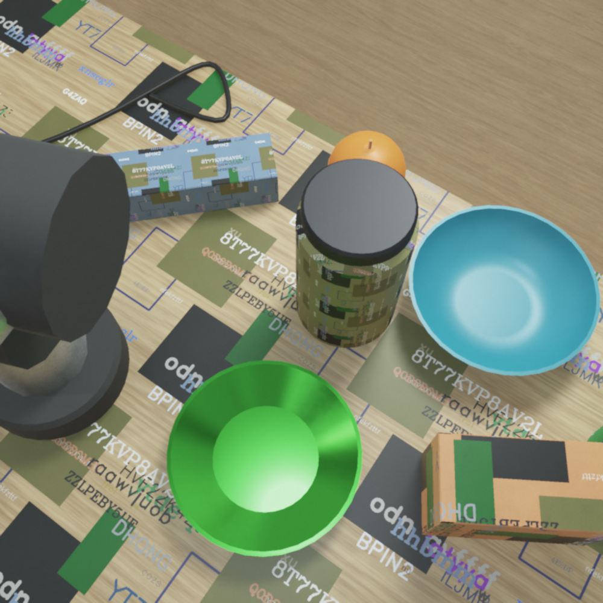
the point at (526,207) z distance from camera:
140.3 centimetres
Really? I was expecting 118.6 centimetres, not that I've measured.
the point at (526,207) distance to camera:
140.3 centimetres
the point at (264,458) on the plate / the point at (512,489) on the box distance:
18.1 centimetres
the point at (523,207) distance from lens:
140.3 centimetres
